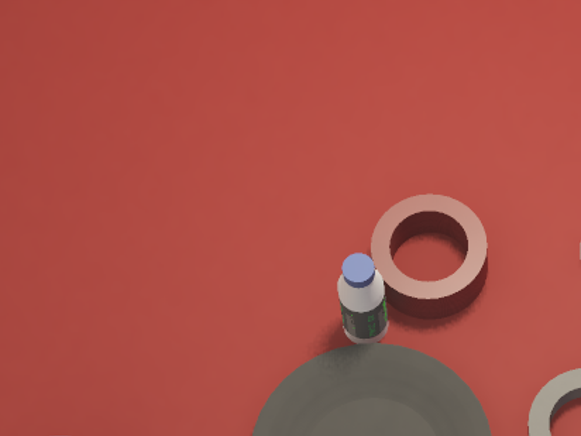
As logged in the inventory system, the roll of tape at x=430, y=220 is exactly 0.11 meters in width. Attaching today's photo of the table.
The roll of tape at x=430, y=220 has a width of 0.11 meters.
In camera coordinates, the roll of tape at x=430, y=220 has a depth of 2.8 meters.
